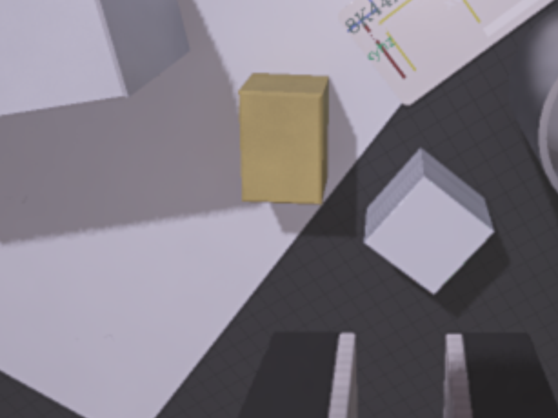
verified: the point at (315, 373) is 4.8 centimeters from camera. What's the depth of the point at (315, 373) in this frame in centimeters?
4.8 centimeters
